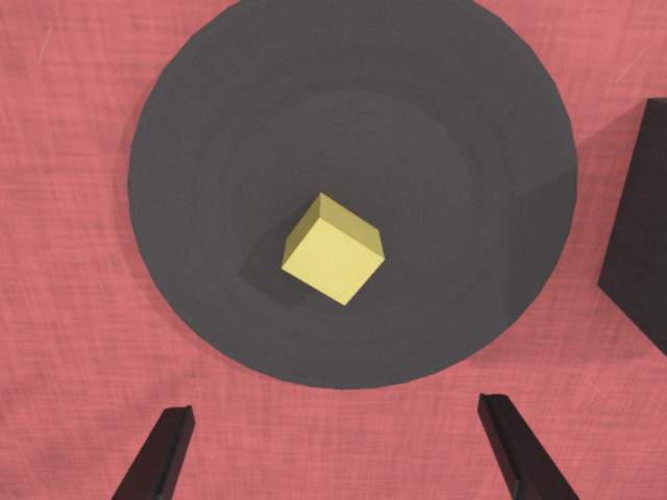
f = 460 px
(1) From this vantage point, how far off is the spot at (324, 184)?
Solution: Maybe 262mm.
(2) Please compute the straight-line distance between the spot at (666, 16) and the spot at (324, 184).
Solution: They're about 189mm apart.
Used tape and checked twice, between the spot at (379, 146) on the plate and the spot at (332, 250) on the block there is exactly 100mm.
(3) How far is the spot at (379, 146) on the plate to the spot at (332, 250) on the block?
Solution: Straight line: 100mm.
